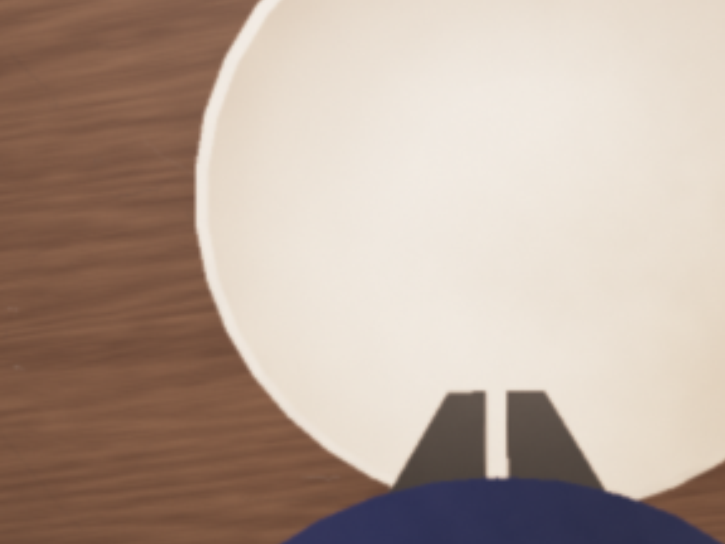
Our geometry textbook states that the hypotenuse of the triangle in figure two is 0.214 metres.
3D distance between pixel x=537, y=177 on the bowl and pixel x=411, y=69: 0.049 metres
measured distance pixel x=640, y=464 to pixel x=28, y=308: 0.205 metres
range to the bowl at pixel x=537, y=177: 0.214 metres
